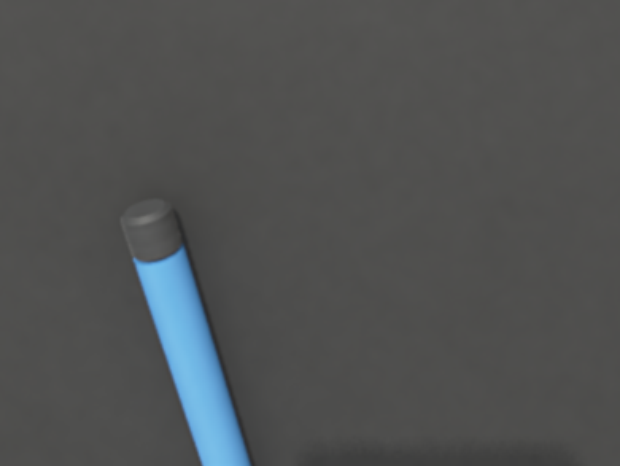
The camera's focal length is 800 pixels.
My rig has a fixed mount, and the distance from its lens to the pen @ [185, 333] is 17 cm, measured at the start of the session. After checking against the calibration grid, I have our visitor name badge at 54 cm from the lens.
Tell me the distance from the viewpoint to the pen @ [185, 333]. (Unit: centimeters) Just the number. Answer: 17
